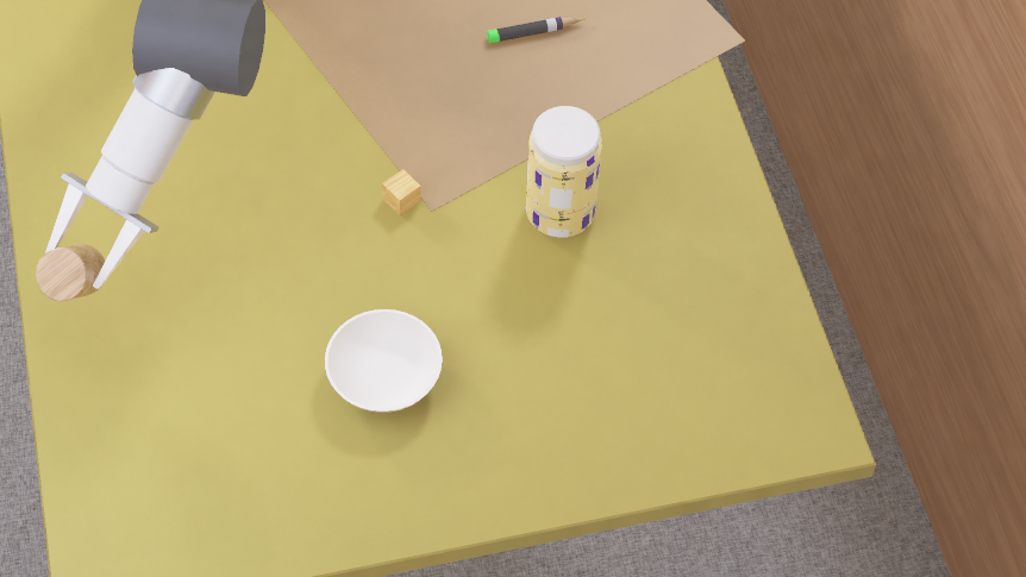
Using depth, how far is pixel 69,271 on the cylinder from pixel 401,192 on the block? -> approx. 0.38 m
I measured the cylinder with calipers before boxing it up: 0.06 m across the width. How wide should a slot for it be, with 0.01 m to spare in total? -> 0.07 m
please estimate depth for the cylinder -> approx. 1.83 m
